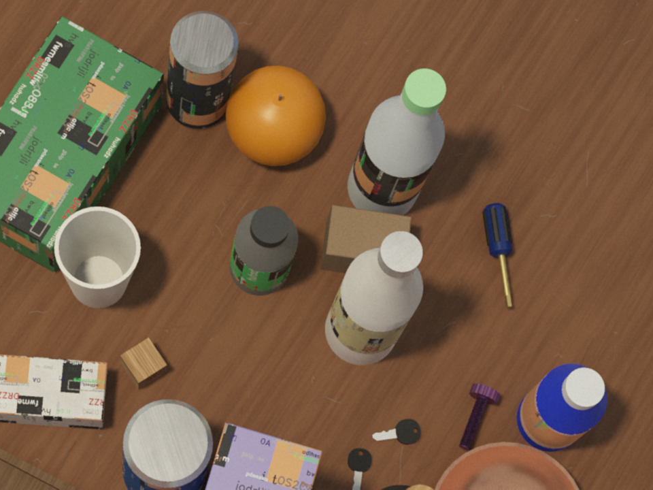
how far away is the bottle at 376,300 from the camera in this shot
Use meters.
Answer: 1.39
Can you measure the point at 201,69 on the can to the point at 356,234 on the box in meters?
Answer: 0.19
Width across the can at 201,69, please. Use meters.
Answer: 0.05
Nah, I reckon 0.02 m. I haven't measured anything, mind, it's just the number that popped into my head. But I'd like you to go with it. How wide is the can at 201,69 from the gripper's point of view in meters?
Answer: 0.05
